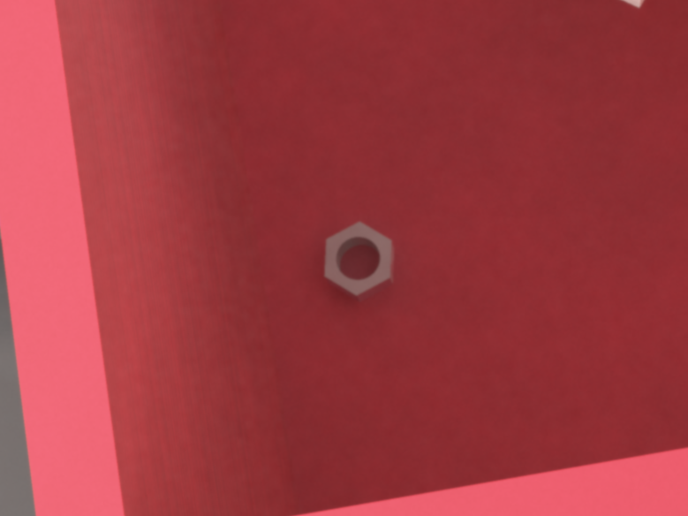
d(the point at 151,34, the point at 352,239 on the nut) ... 4.9 inches
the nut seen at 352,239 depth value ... 19.3 inches
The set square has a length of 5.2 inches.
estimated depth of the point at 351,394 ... 19.2 inches
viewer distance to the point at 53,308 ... 10.8 inches
